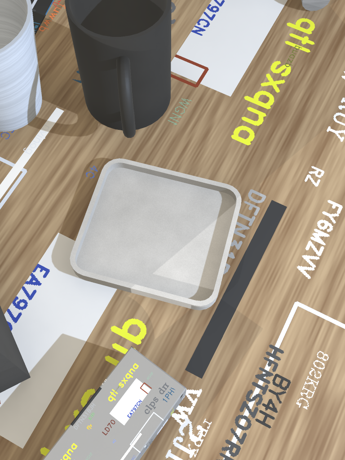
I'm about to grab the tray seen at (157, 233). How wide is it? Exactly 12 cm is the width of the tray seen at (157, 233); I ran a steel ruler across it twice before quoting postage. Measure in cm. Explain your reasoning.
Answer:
Physical span ≈ 12.0 cm, as given
So the width is 12.0 cm.
